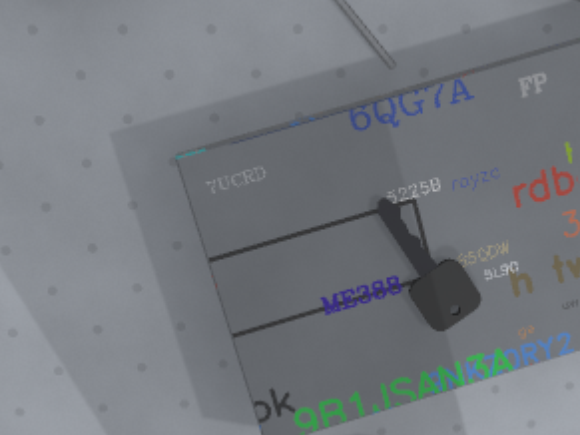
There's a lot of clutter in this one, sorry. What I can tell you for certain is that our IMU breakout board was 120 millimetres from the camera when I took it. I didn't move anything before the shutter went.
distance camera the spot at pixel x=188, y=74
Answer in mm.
~351 millimetres
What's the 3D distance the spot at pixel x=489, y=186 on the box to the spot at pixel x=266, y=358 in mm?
~101 millimetres
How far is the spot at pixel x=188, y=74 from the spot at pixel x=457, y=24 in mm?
~100 millimetres
